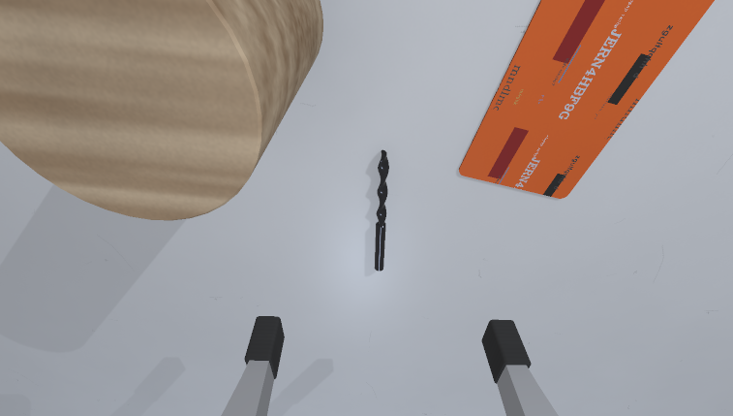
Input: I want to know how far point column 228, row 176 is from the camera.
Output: around 59 mm
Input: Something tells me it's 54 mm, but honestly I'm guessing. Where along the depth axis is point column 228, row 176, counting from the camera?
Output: around 59 mm
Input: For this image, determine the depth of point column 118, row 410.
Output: around 312 mm
